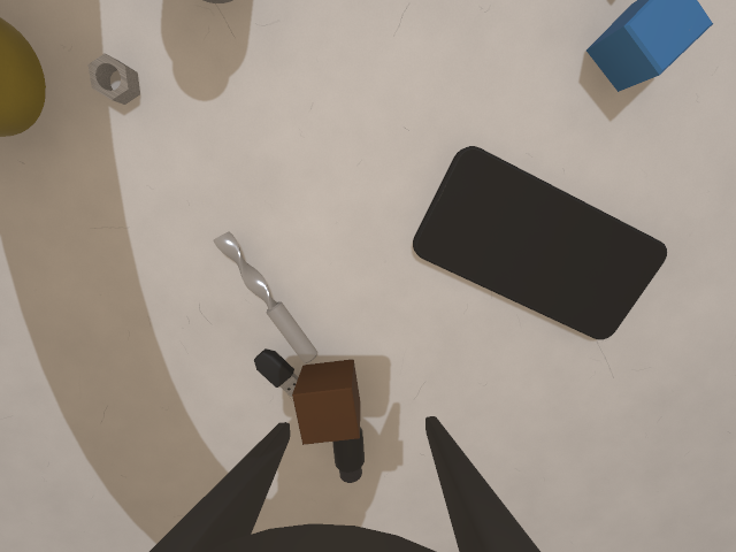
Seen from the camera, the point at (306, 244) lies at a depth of 20.6 cm.
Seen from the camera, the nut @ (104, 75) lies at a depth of 17.8 cm.
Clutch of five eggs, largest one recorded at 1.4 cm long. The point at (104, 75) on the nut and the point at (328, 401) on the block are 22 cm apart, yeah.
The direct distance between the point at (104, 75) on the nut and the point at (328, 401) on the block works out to 22 cm.
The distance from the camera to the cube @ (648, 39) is 15.4 cm.
